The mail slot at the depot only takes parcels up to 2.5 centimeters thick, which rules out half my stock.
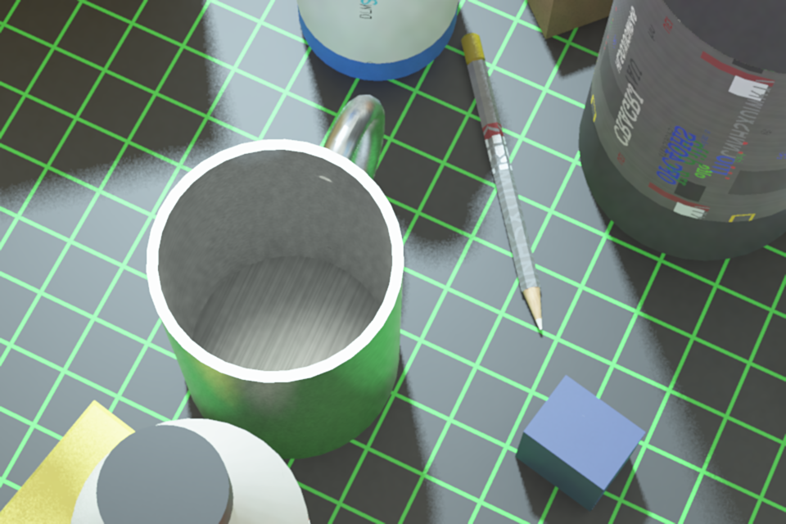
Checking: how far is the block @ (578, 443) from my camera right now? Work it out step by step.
Real size ≈ 3.2 cm
Edges: (537, 413), (618, 472)
Size in pixels = √((618 − 537)² + (472 − 413)²) = 100 px
Focal length ≈ 1740 px
Distance from the camera = focal length × real size / size in pixels = 1740 × 3.2 / 100 = 55.7 cm
